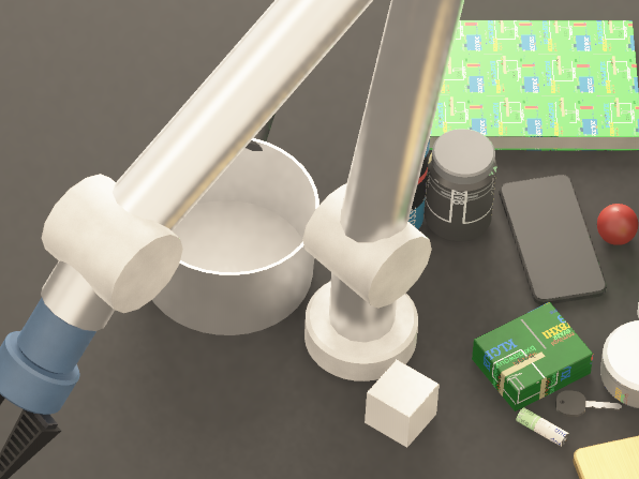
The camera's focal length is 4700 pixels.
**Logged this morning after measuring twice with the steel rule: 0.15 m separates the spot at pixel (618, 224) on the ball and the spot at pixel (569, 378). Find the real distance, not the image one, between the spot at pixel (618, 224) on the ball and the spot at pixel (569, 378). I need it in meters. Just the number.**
0.15

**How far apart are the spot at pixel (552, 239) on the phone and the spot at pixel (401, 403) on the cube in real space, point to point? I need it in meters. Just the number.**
0.24

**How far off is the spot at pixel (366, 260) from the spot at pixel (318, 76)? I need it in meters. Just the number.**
0.35

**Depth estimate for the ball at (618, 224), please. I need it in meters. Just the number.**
3.83

